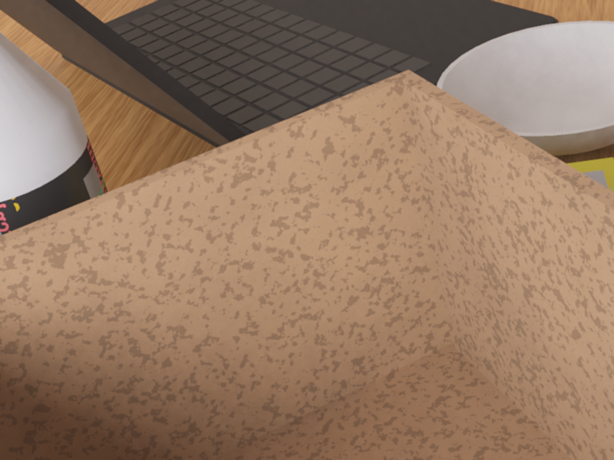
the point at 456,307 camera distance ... 0.4 meters
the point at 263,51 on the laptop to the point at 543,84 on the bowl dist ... 0.19 meters
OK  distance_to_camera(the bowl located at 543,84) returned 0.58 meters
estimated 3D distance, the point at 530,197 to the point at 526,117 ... 0.26 meters
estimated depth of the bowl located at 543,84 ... 0.58 meters
